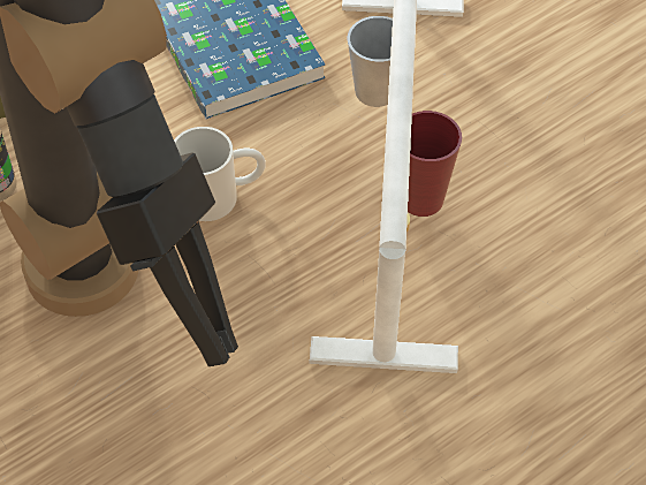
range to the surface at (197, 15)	1.66 m
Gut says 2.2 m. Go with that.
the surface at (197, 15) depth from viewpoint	1.66 m
